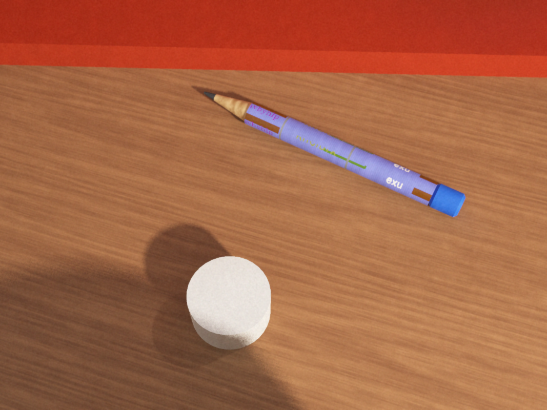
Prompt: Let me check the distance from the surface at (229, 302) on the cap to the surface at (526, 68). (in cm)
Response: 15.1 cm.

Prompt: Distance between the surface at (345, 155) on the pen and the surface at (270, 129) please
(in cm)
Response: 2.9 cm.

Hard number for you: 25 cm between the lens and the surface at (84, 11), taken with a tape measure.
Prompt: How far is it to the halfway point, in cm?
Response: 12.5 cm.

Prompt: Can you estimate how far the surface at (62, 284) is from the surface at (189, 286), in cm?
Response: 4.6 cm.

